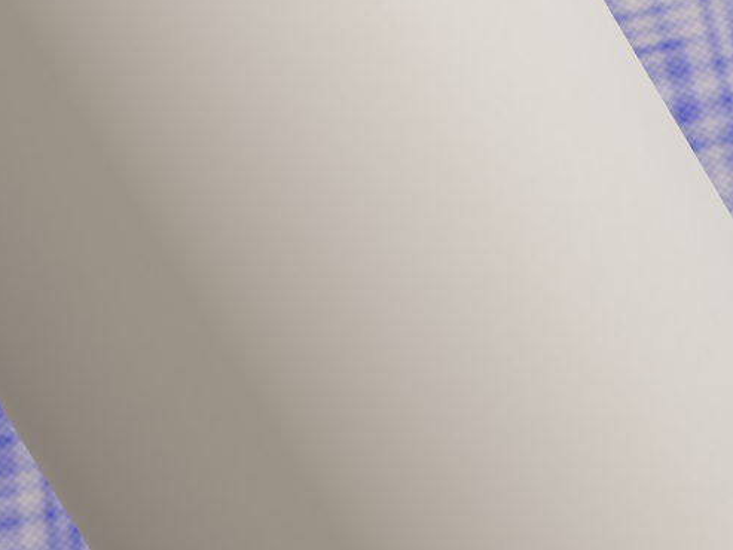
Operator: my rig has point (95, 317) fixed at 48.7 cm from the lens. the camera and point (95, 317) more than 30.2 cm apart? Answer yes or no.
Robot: yes
